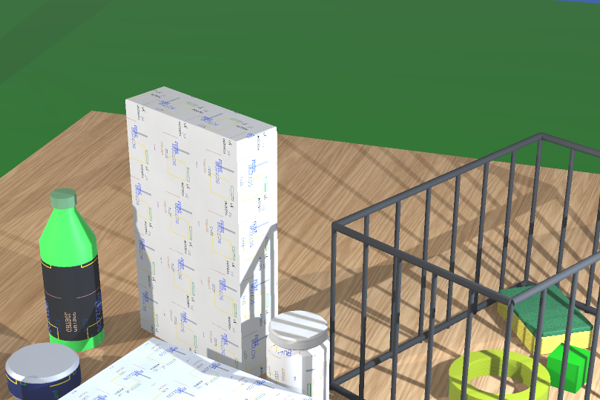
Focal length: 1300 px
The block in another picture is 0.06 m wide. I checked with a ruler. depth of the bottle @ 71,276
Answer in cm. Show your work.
Real size: about 20.0 cm
Opposite edges: (62, 189), (78, 351)
Size in the image = sqrt((78 - 62)^2 + (351 - 189)^2) = 163 px
Depth = focal length * real size / size in the image = 1300 * 20.0 / 163 = 159.5 cm
